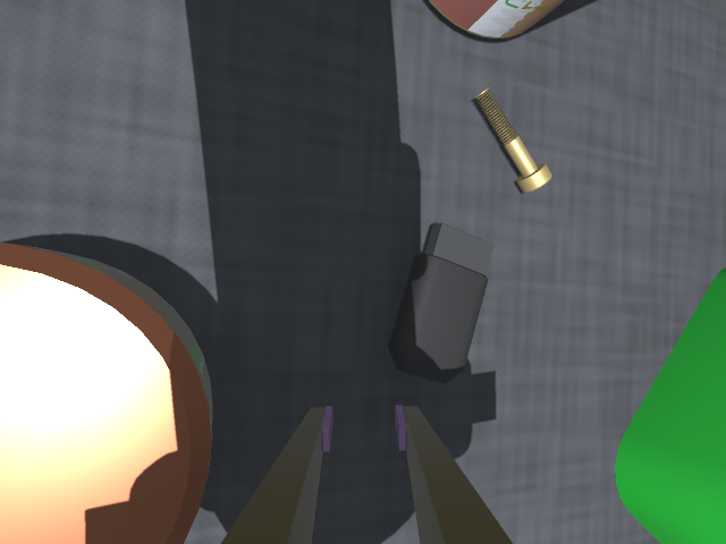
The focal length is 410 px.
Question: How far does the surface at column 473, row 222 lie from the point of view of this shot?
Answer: Roughly 0.149 m.

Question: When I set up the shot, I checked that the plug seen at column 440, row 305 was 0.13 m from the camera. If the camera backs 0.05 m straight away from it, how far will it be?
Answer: 0.18 m.

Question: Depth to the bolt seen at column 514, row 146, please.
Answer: Roughly 0.148 m.

